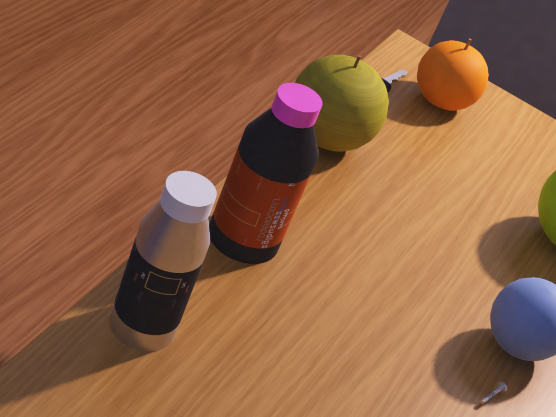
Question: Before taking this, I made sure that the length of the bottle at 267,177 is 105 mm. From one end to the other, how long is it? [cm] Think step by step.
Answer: True size = 10.5 cm (from the question)
Answer: 10.5 cm
